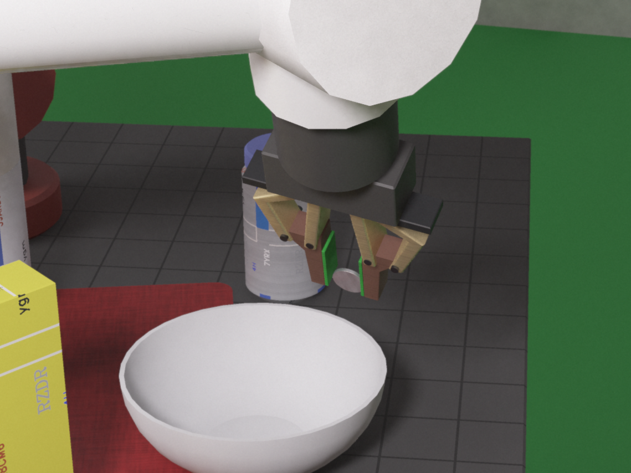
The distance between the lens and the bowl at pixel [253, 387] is 1.11 metres.
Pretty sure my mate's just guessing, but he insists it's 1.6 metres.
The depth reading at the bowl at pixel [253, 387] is 1.11 metres.
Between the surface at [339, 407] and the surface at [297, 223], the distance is 0.23 metres.
